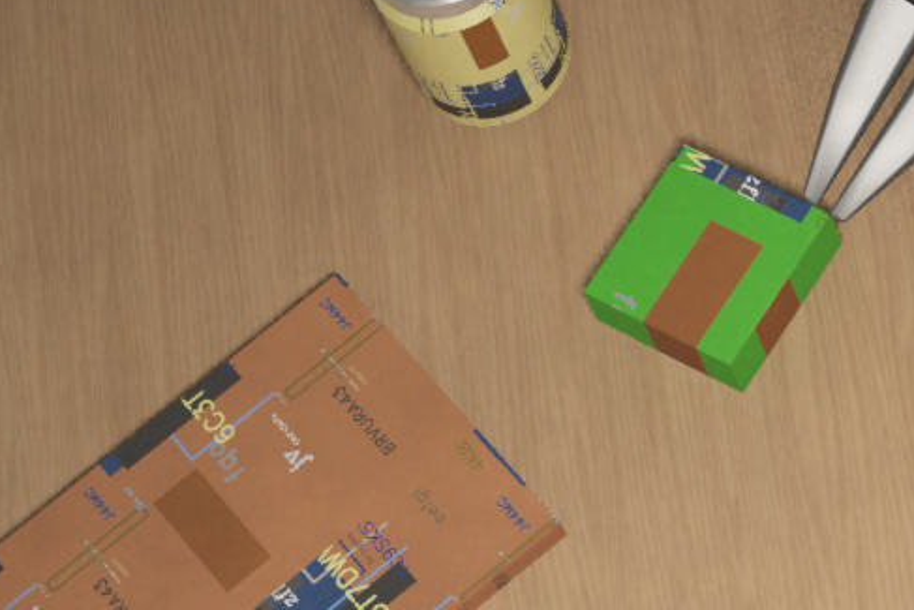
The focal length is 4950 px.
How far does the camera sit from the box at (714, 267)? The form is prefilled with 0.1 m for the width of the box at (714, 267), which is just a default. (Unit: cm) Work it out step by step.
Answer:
True size ≈ 8.0 cm
Opposite edges: (635, 215), (792, 318)
Apparent size = sqrt((792 - 635)^2 + (318 - 215)^2) = 188 px
Depth = focal length * true size / apparent size = 4950 * 8.0 / 188 = 210.6 cm
